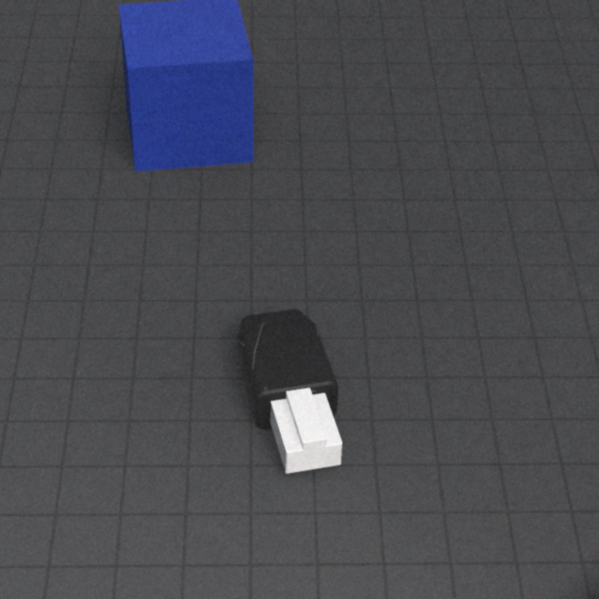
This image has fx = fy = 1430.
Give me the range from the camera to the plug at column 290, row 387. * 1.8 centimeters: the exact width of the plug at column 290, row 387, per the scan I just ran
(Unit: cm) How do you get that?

True size = 1.8 cm (your figure)
Edge pixels: (249, 403), (335, 378)
Size in the image = √((335 − 249)² + (403 − 378)²) = 90 px
Distance from the camera = focal length × true size / size in the image = 1430 × 1.8 / 90 = 28.6 cm
